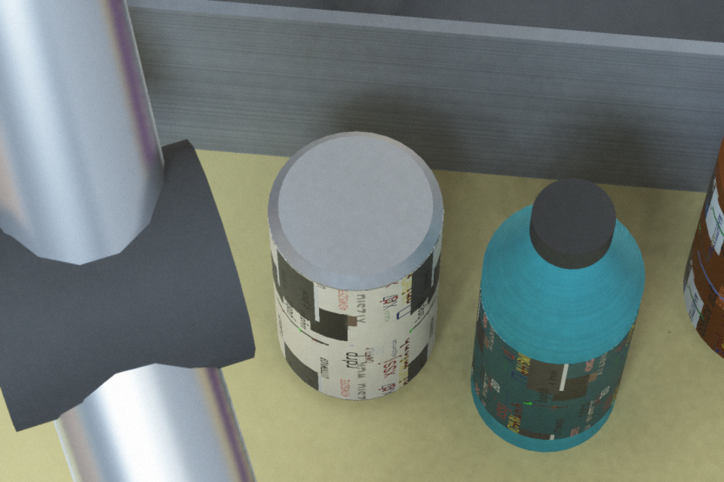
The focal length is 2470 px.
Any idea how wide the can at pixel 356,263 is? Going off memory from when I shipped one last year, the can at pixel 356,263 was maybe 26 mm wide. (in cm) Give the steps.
Depth ~ 94.0 cm
Endpoints: (272, 266), (440, 266)
Size in pixels = 440 - 272 = 168 px
Physical size = depth * size in pixels / focal length = 94.0 * 168 / 2470 = 6.4 cm
